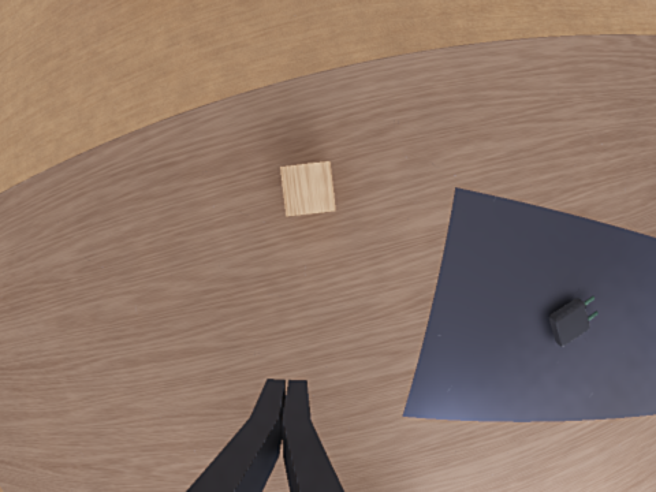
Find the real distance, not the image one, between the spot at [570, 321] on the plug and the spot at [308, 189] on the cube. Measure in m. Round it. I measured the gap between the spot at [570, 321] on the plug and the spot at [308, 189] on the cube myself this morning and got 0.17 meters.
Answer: 0.17 meters
